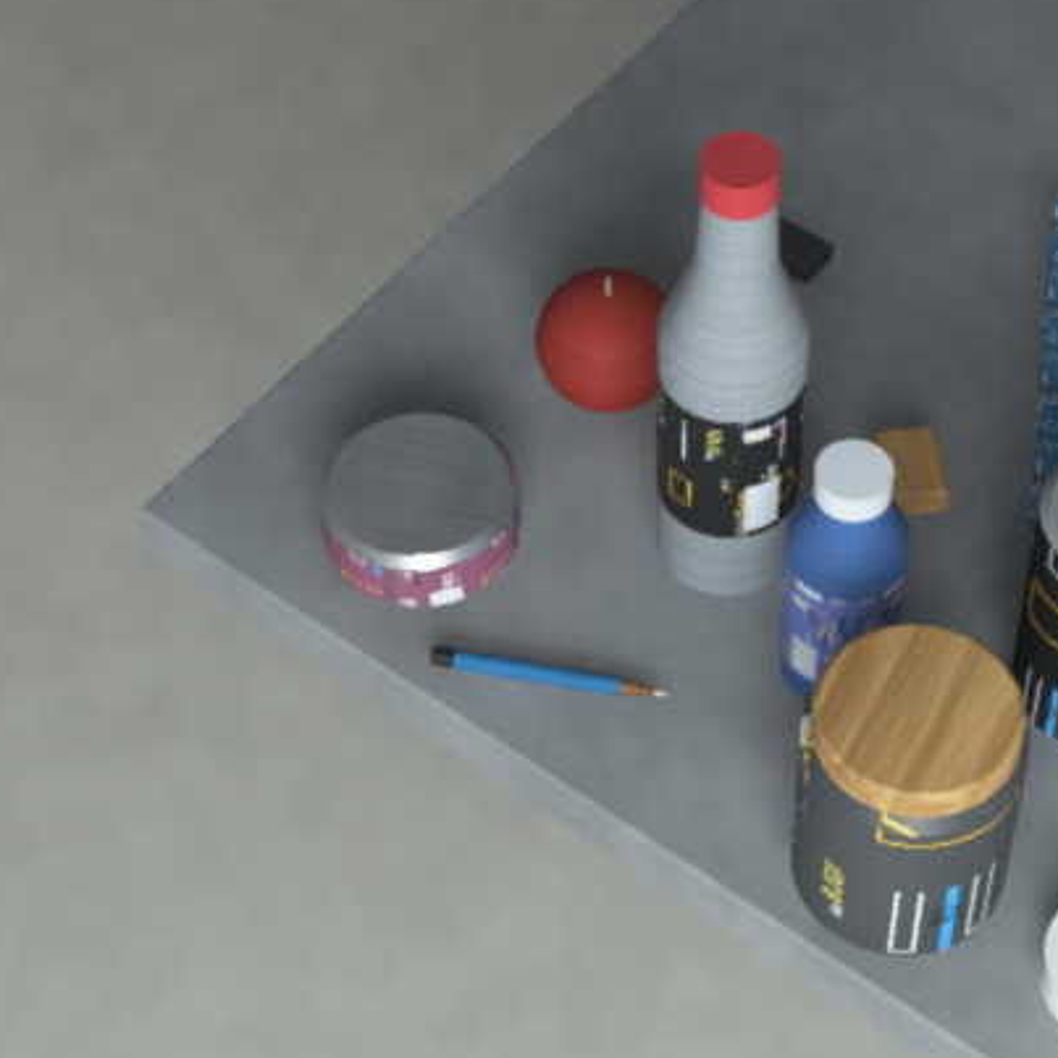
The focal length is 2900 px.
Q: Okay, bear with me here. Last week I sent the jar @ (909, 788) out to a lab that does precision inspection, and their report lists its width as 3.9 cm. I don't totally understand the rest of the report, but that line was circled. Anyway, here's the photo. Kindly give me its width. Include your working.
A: Physical span ≈ 3.9 cm (as stated)
There's nothing to calculate: the width is 3.9 cm.
